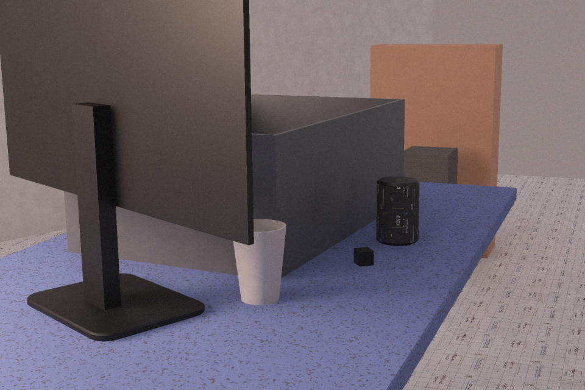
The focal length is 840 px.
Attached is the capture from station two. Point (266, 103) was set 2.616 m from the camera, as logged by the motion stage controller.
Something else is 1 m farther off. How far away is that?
3.616 m
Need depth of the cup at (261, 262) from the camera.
1.584 m
